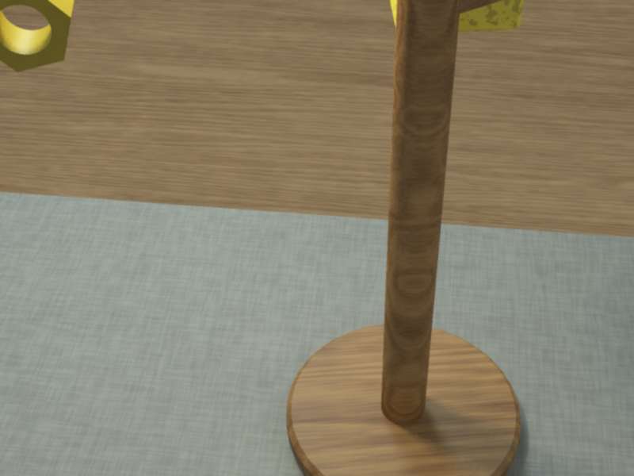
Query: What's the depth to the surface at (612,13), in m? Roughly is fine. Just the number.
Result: 2.42
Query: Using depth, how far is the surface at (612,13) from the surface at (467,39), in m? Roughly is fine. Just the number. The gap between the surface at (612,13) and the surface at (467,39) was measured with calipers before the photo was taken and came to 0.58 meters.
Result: 0.58
